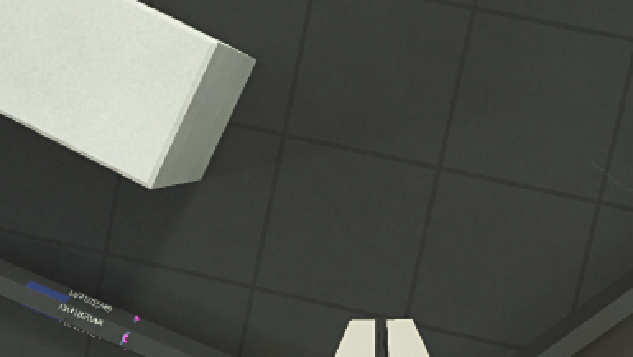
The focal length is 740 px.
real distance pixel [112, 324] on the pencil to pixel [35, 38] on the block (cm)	6.8
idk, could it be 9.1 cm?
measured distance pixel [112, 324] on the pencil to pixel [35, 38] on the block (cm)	6.8
